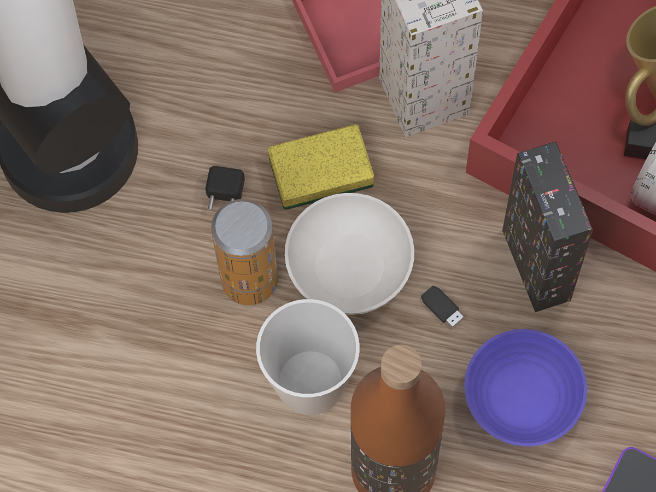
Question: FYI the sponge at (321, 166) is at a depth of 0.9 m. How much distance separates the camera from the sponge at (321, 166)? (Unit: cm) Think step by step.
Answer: Distance from the camera ~ 90.0 cm (from the question)
Answer: 90.0 cm
